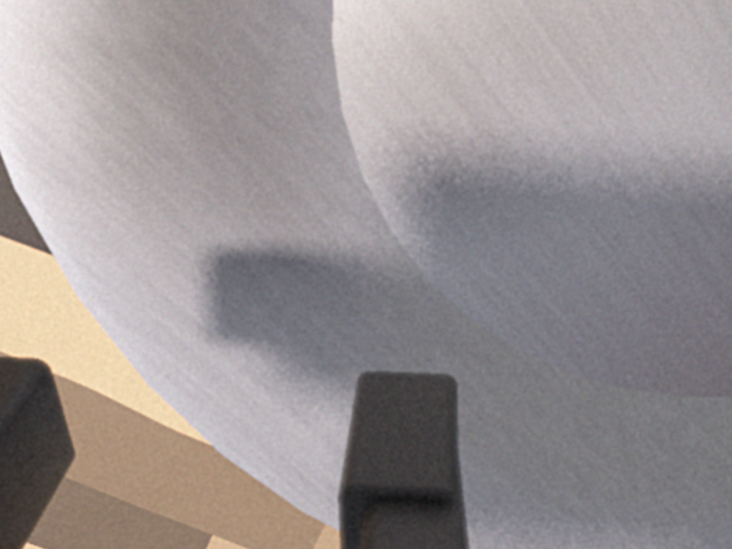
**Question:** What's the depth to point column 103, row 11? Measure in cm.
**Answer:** About 10.3 cm.

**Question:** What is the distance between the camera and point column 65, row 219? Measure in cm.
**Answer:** Around 11.5 cm.

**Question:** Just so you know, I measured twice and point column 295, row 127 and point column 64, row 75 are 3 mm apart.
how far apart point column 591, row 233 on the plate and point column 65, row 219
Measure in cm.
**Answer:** roughly 7.6 cm

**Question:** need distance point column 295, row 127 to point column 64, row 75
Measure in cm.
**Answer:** About 3 cm, going by the photo. Is 3 mm a typo?

